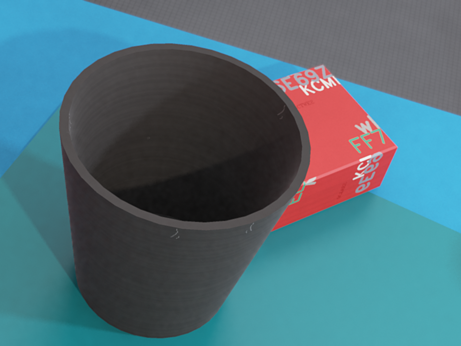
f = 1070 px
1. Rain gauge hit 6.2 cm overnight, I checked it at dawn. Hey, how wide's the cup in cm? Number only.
7.8
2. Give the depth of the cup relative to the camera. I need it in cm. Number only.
40.6
